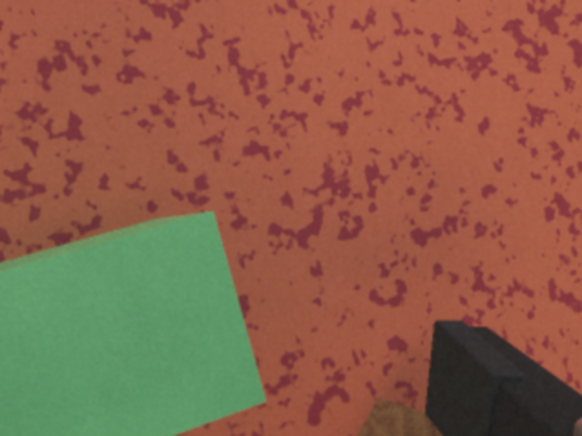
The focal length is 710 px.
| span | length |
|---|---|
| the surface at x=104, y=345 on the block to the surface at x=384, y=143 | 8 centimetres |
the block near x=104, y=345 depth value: 10 centimetres
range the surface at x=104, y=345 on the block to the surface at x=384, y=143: 8 centimetres
